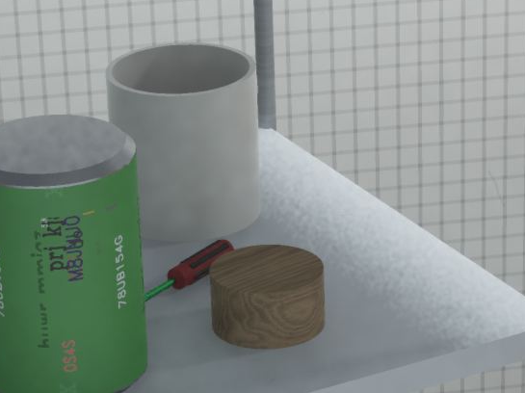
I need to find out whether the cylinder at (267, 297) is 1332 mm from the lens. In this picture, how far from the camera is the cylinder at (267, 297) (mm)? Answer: I'd estimate 1127 millimeters.
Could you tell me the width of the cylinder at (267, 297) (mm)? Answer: Maybe 51 millimeters.
